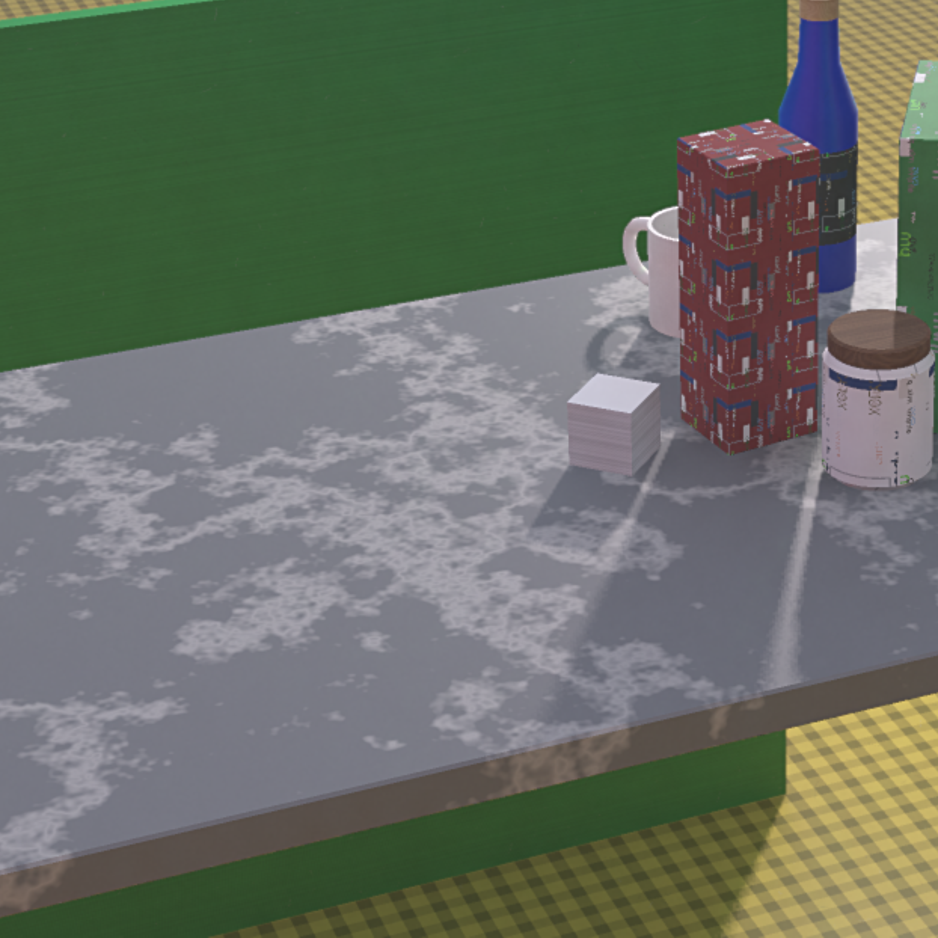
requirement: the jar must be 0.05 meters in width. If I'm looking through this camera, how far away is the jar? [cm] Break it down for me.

Actual size ~ 7.3 cm
Opposite edges: (822, 400), (932, 400)
Size in the image = 932 - 822 = 110 px
Focal length ~ 2930 px
Distance from the camera = focal length * actual size / size in the image = 2930 * 7.3 / 110 = 194.4 cm
